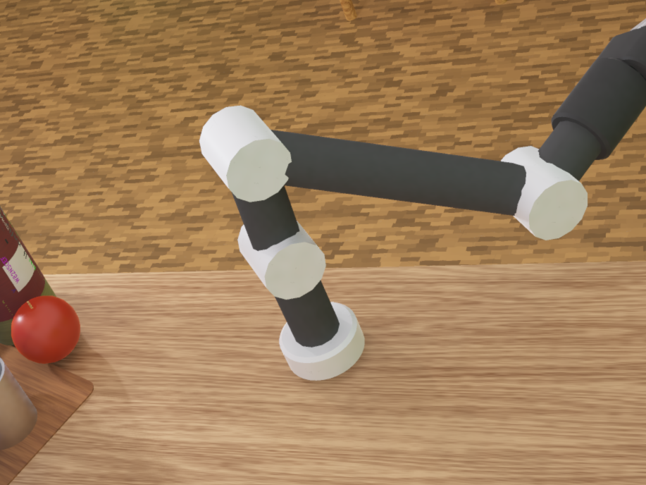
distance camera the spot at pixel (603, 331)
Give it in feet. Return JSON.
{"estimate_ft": 4.3}
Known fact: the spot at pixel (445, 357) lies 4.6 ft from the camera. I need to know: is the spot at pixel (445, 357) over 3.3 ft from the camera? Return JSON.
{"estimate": true}
